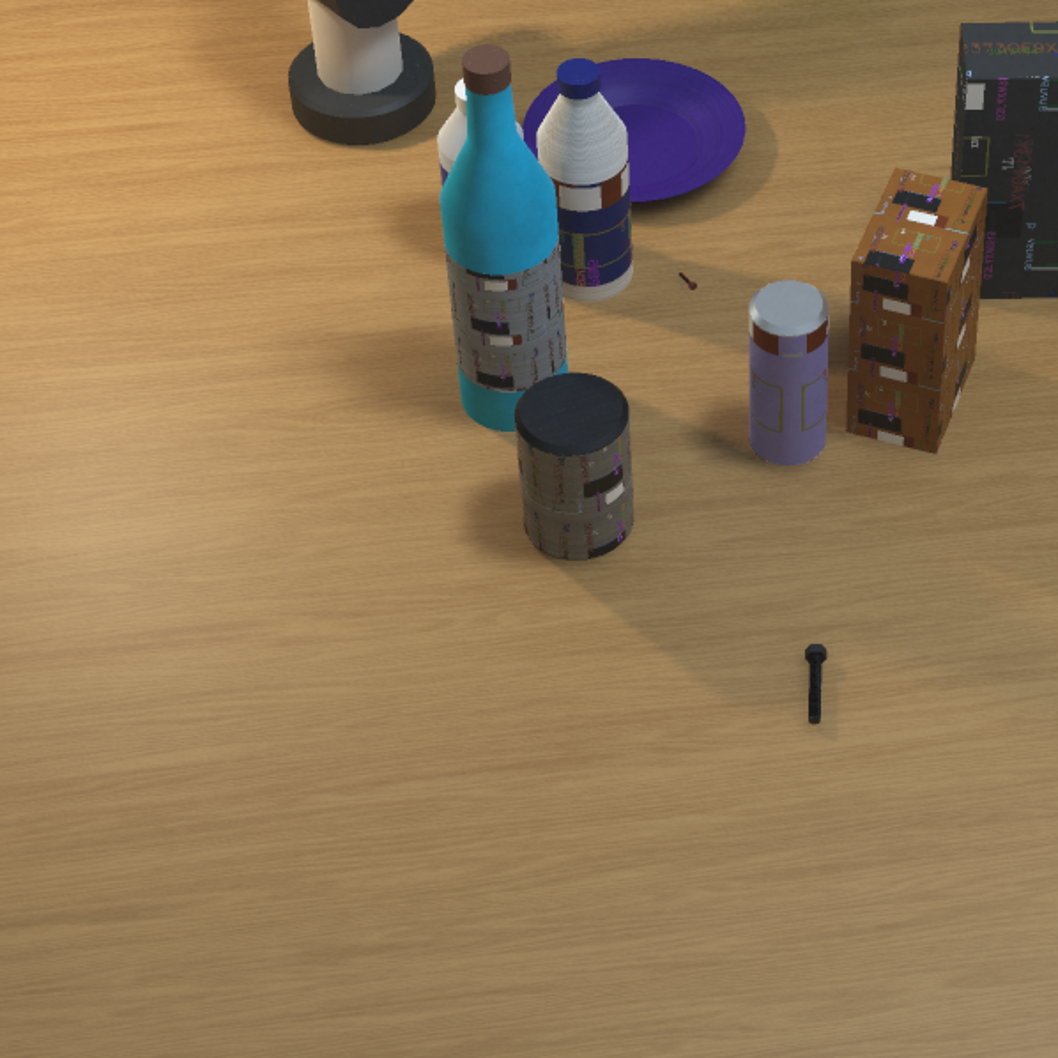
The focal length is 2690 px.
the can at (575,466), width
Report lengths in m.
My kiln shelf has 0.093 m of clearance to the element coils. 0.07 m.
